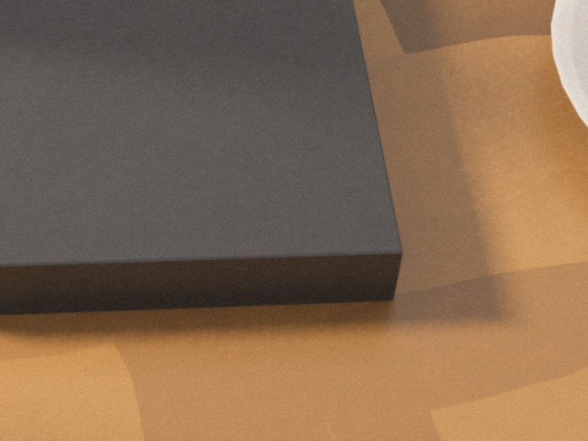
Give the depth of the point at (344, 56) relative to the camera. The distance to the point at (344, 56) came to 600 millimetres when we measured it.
600 millimetres
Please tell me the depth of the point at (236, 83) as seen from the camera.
about 588 millimetres
